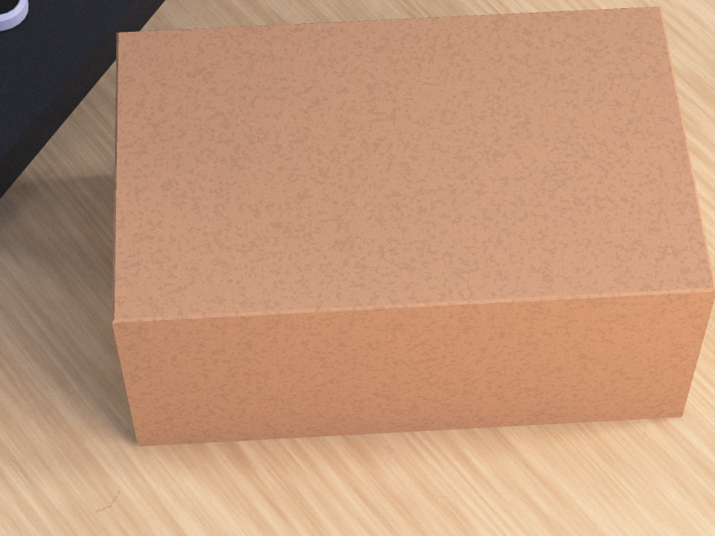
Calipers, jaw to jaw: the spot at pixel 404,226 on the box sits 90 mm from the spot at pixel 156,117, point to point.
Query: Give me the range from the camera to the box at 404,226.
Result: The camera is 587 mm from the box at 404,226.
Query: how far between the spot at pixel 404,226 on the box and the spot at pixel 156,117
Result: 90 mm
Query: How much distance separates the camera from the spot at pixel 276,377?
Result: It's 601 mm away.
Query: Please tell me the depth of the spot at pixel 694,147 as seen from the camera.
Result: 701 mm.
